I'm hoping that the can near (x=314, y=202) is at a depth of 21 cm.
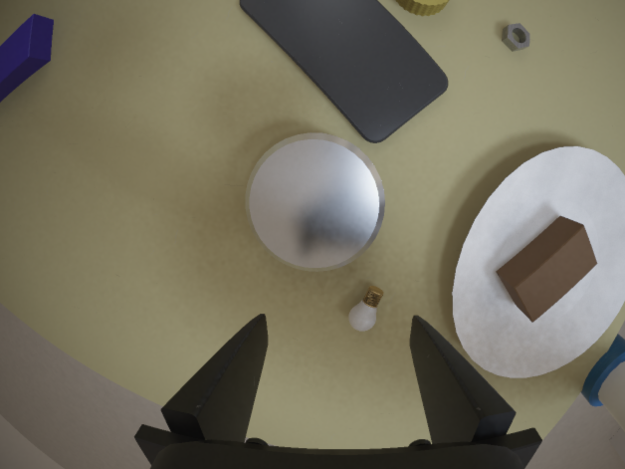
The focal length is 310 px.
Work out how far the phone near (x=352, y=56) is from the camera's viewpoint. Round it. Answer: 18 cm
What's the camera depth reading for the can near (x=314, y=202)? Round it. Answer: 18 cm
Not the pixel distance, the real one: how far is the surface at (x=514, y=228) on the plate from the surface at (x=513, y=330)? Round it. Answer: 9 cm
